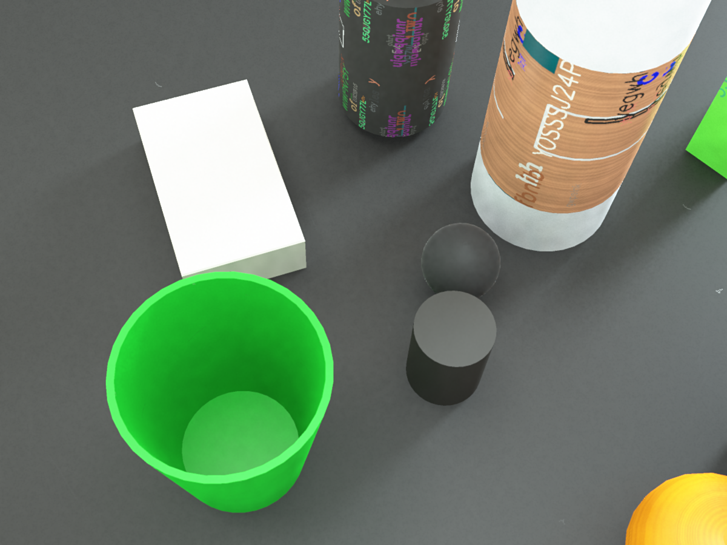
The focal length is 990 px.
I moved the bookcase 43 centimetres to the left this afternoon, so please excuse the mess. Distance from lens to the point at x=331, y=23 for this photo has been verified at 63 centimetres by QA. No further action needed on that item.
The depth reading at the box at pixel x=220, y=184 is 54 centimetres.
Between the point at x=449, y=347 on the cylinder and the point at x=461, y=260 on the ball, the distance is 6 centimetres.
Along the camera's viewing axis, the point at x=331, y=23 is 63 centimetres out.
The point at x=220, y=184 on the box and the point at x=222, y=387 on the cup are 11 centimetres apart.
